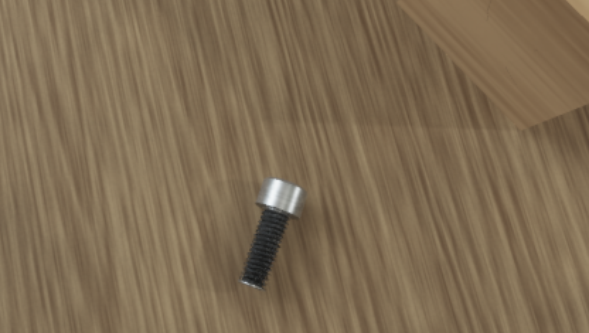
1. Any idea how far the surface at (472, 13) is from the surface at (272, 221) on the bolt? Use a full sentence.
The distance from the surface at (272, 221) on the bolt to the surface at (472, 13) is 0.076m.
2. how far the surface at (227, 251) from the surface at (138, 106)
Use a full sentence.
The segment joining the surface at (227, 251) and the surface at (138, 106) has a length of 0.047m.
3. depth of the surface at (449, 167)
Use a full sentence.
Seen from the camera, the surface at (449, 167) lies at a depth of 0.199m.
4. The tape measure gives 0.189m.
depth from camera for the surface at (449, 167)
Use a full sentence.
Seen from the camera, the surface at (449, 167) lies at a depth of 0.189m.
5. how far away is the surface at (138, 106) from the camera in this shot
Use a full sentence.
The surface at (138, 106) has a depth from the camera of 0.174m.
